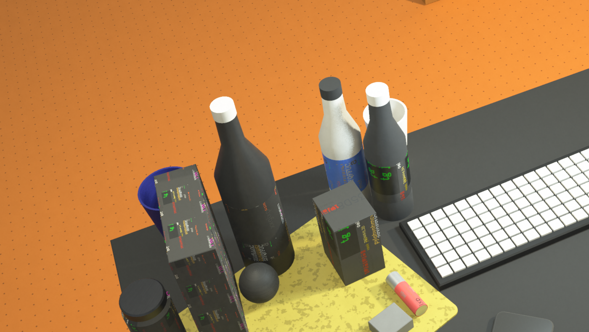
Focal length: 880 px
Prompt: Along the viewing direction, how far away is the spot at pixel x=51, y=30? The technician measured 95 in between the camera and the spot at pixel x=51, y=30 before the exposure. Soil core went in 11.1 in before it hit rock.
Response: 95 in

